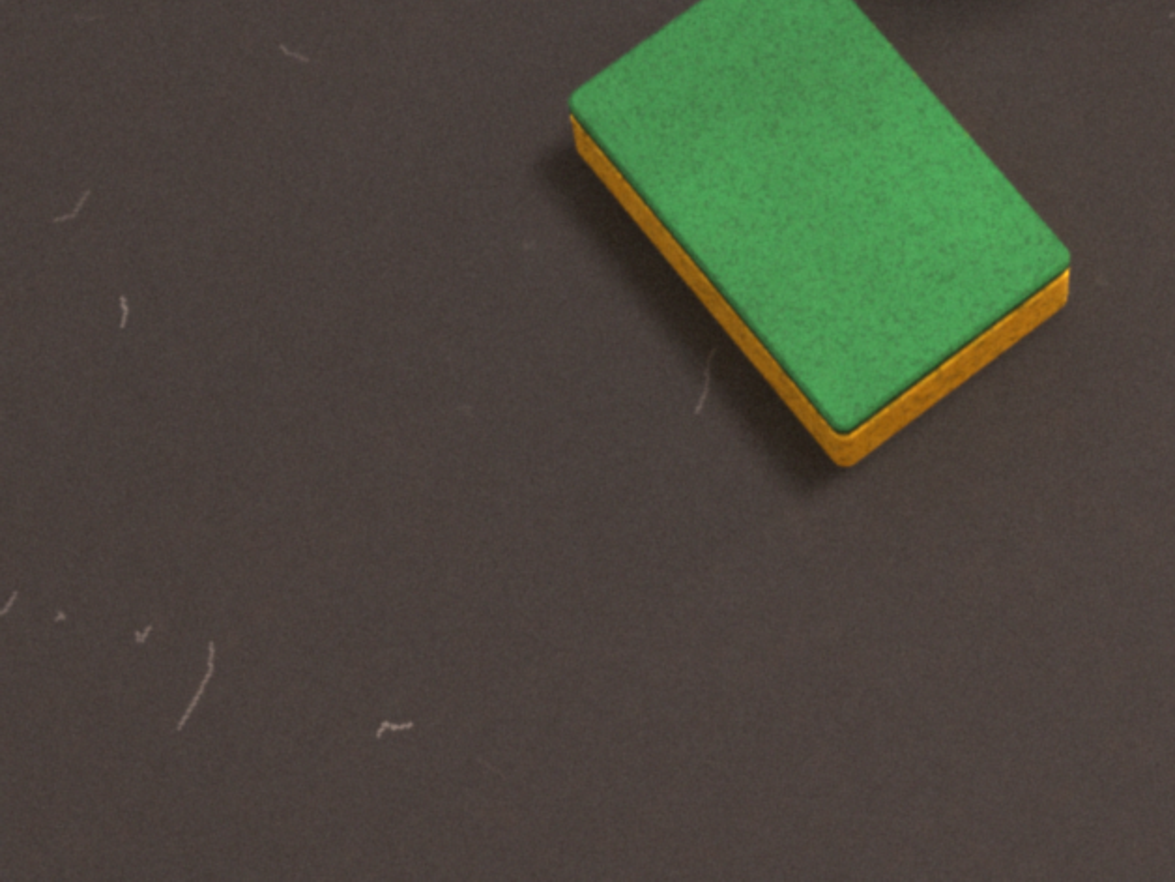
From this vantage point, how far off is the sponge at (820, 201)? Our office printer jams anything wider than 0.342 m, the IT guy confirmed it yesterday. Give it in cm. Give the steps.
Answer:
Physical size: about 7.2 cm
Opposite edges: (699, 297), (938, 99)
Size in pixels = sqrt((938 - 699)^2 + (297 - 99)^2) = 310 px
Focal length: about 4570 px
Distance from the camera = focal length * physical size / size in pixels = 4570 * 7.2 / 310 = 106.1 cm
